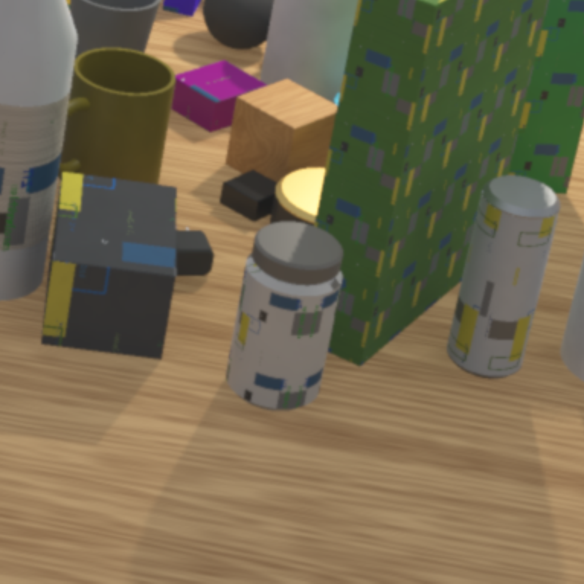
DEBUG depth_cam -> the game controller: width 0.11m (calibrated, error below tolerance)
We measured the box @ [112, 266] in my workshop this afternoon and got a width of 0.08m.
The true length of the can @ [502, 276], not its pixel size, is 0.14m.
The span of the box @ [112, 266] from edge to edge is 0.08m.
